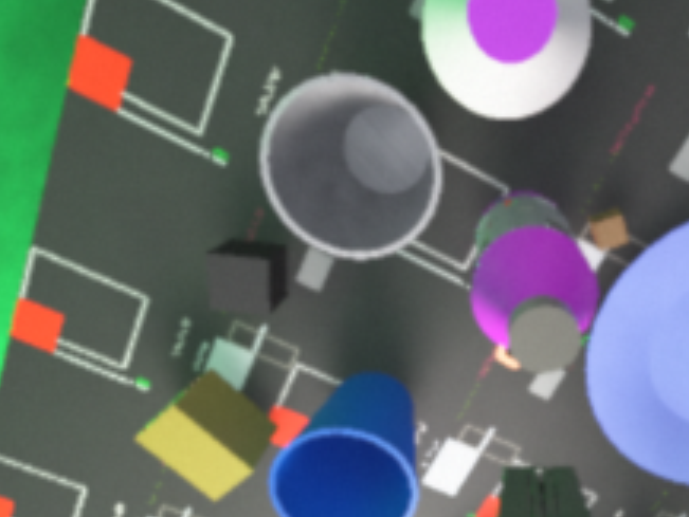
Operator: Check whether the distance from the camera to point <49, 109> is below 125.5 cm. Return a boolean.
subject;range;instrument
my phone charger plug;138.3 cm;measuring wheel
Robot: true
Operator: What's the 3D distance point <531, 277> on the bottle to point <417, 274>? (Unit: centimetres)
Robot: 16.6
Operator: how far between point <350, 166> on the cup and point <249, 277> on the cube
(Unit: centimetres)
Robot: 9.5
